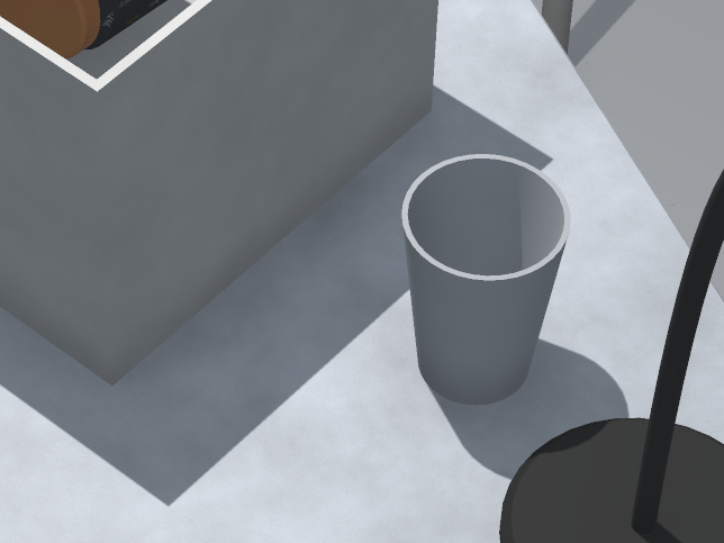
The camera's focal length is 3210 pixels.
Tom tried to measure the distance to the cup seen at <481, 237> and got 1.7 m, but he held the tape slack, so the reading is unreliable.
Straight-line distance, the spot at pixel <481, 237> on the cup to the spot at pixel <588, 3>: 1.51 m.
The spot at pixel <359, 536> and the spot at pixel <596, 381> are 0.16 m apart.
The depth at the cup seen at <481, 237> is 1.65 m.
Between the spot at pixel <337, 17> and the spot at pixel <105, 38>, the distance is 0.16 m.
